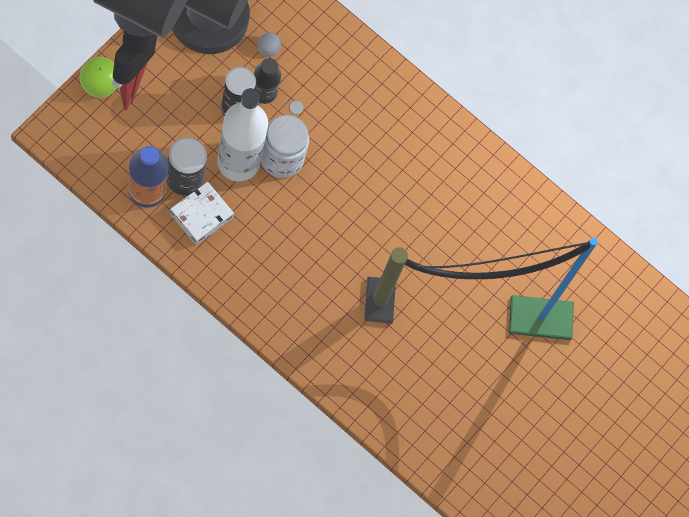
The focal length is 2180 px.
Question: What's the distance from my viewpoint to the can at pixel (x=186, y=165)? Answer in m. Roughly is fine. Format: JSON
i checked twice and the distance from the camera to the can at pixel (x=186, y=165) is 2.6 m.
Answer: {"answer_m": 2.6}

